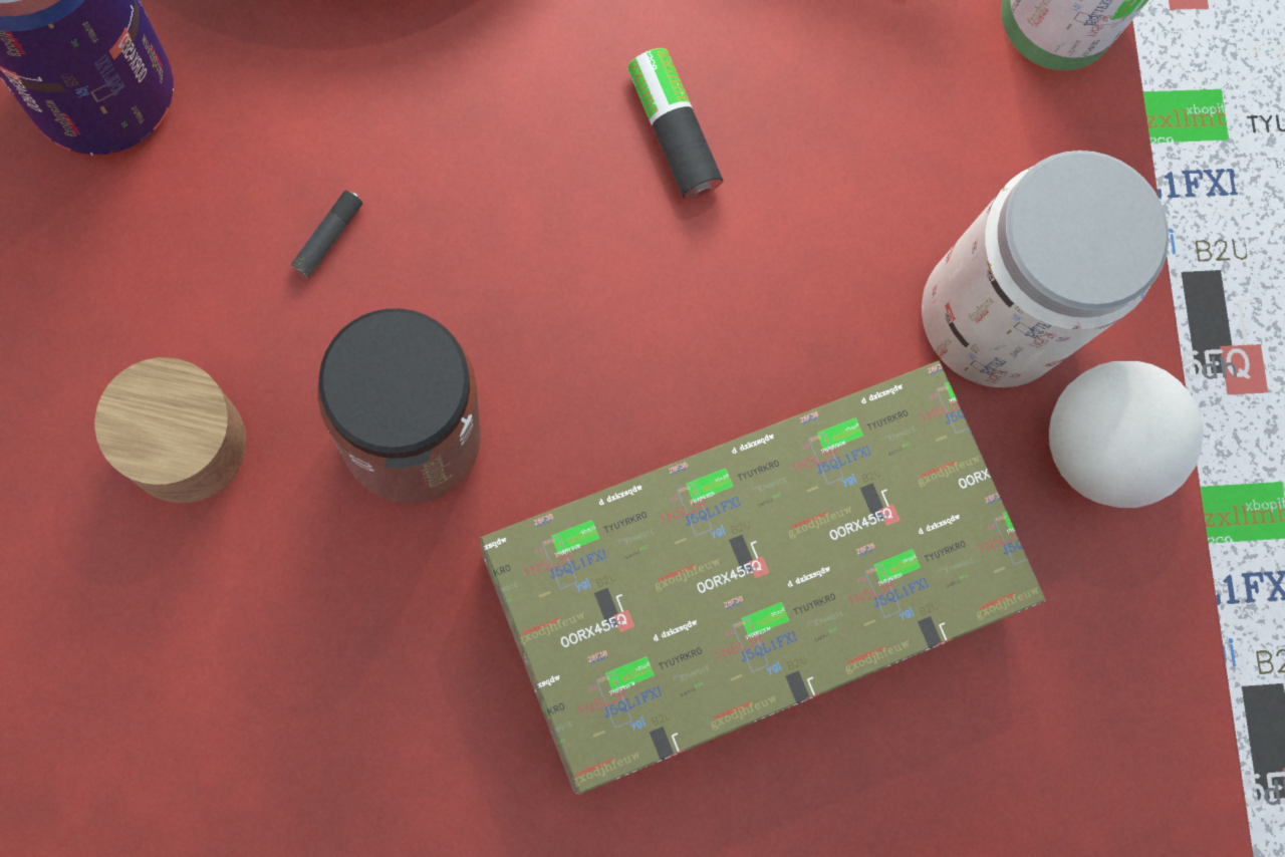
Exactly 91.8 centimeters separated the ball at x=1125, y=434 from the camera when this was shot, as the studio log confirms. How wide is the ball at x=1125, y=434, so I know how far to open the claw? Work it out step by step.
Distance from the camera ~ 91.8 cm (your figure)
Edges: (1049, 434), (1202, 434)
Apparent span = 1202 - 1049 = 153 px
Focal length ~ 1590 px
True span = distance from the camera * apparent span / focal length = 91.8 * 153 / 1590 = 8.8 cm
